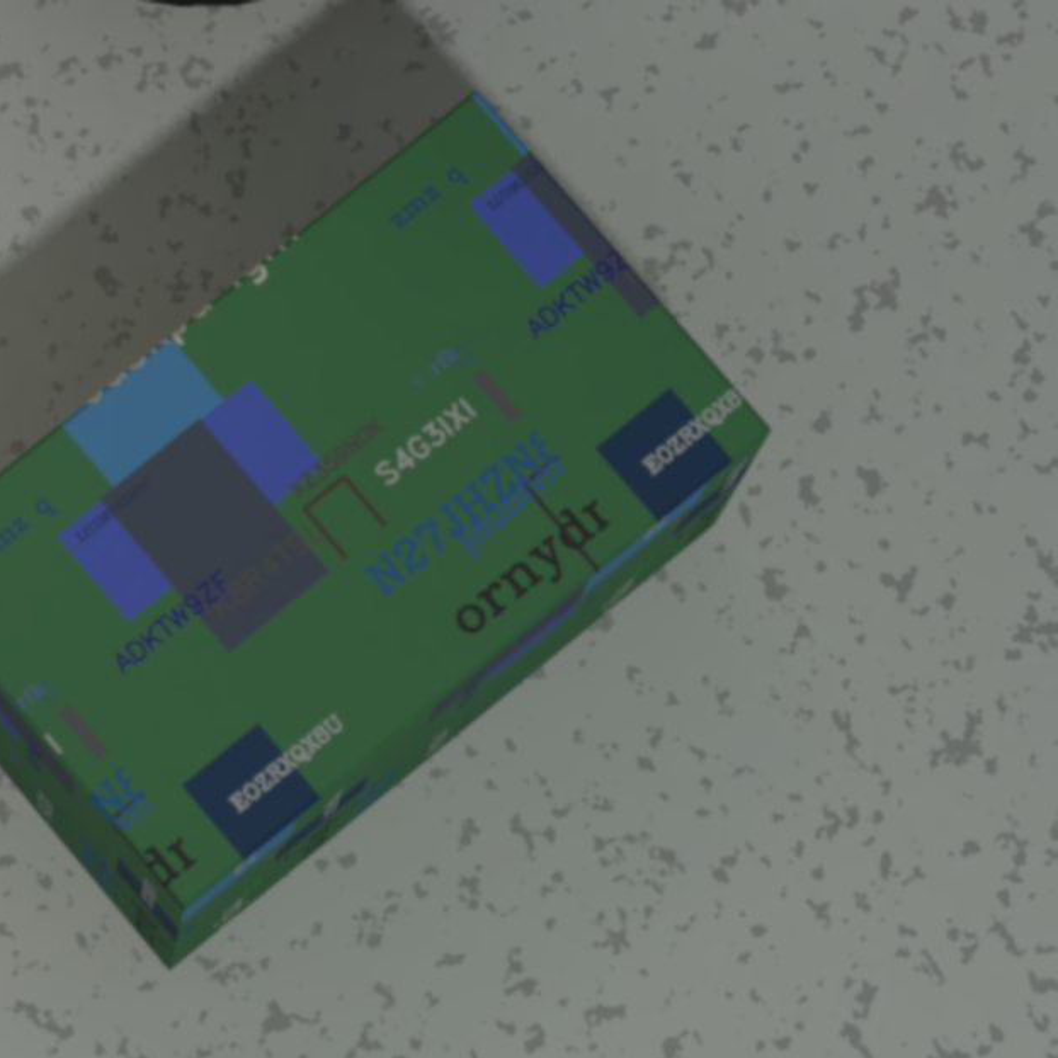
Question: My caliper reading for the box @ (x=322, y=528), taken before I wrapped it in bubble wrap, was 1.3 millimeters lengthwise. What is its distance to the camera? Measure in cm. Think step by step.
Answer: 1.3 millimeters can't be right, so I'll go by the picture.
Physical size ≈ 13.0 cm
Endpoints: (11, 780), (633, 270)
Apparent size = √((633 - 11)² + (780 - 270)²) = 804 px
Focal length ≈ 5750 px
Distance from the camera = focal length · physical size / apparent size = 5750 · 13.0 / 804 = 93.0 cm
